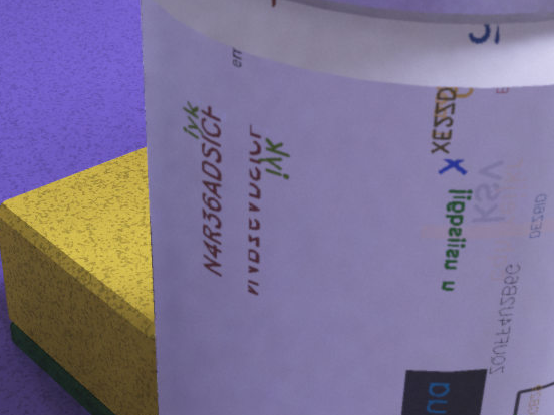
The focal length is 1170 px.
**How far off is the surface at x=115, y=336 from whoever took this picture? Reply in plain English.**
The depth is 240 mm.

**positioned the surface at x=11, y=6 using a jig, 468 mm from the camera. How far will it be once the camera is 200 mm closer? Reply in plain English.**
That would be 268 mm.

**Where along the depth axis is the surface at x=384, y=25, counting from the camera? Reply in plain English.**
That's 126 mm.

